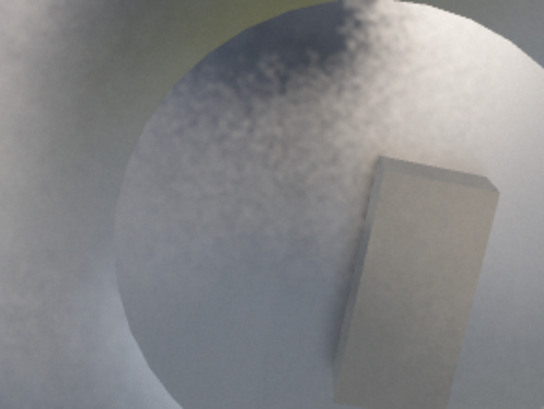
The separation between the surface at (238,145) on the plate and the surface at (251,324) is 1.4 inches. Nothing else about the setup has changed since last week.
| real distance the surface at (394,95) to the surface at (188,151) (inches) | 1.6 |
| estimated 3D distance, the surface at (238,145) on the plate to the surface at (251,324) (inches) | 1.4 |
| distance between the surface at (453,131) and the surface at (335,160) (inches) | 0.9 |
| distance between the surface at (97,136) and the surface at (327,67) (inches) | 1.7 |
